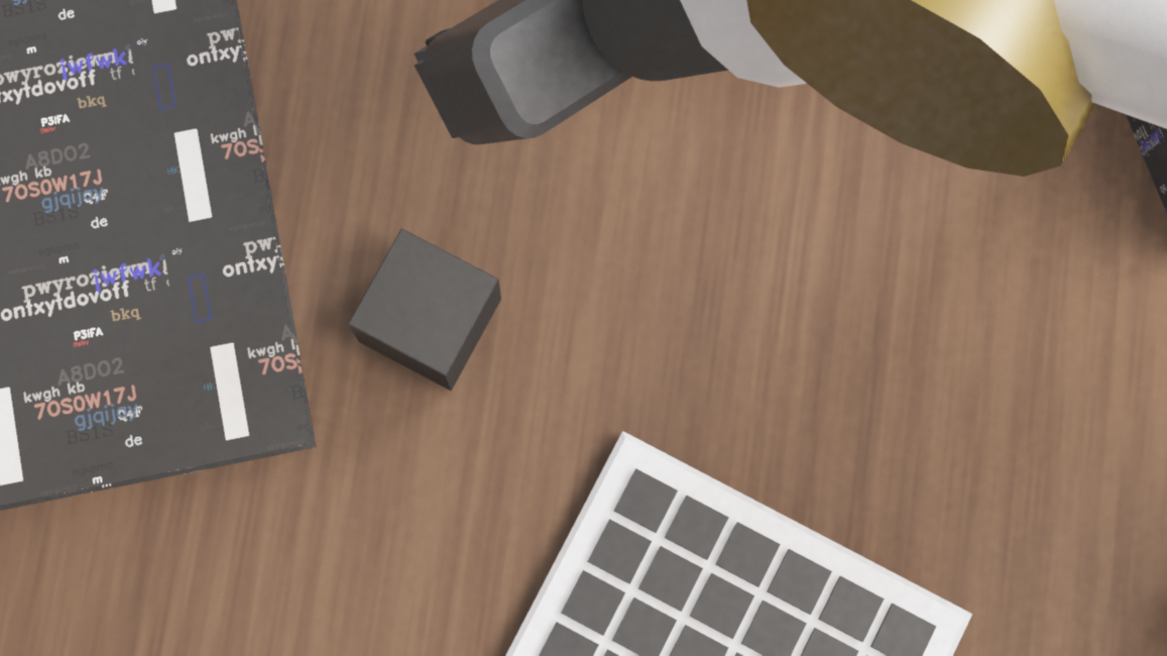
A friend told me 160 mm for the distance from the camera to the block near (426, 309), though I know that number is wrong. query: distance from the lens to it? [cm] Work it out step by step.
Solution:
Real size ≈ 4.1 cm
Edge pixels: (372, 280), (480, 338)
Size in the image = √((480 - 372)² + (338 - 280)²) = 123 px
Focal length ≈ 1790 px
Distance from the camera = focal length × real size / size in the image = 1790 × 4.1 / 123 = 59.7 cm
